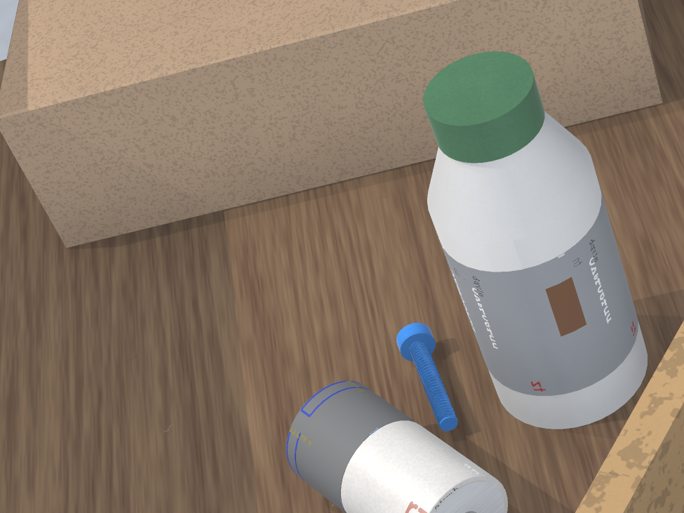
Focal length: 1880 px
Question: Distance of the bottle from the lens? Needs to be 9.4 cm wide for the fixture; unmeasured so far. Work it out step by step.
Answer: Real size ≈ 4.6 cm
Endpoints: (449, 266), (607, 213)
Size in the image = sqrt((607 - 449)^2 + (266 - 213)^2) = 167 px
Distance from the camera = focal length * real size / size in the image = 1880 * 4.6 / 167 = 51.8 cm
